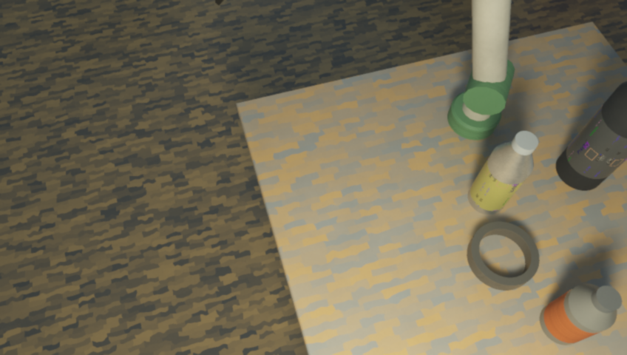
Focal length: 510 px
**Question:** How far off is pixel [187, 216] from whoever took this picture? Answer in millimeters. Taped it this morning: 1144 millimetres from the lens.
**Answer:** 1144 millimetres from the camera.

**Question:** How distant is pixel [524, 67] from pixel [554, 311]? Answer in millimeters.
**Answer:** Straight line: 365 millimetres.

